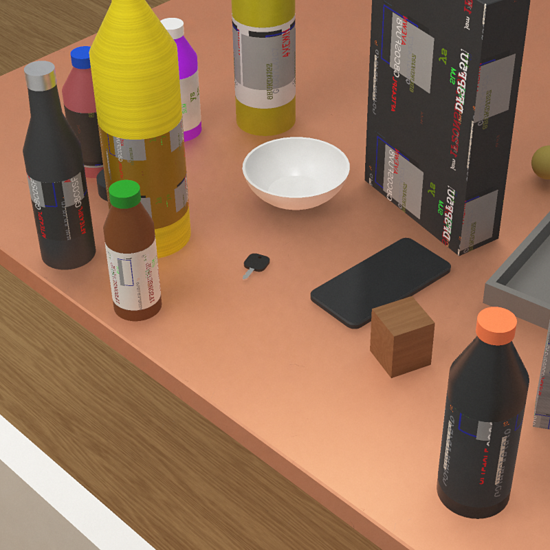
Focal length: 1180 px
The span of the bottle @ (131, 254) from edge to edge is 0.048 metres.
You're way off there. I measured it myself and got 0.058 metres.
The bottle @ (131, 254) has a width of 0.058 metres.
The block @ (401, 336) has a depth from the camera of 1.345 metres.
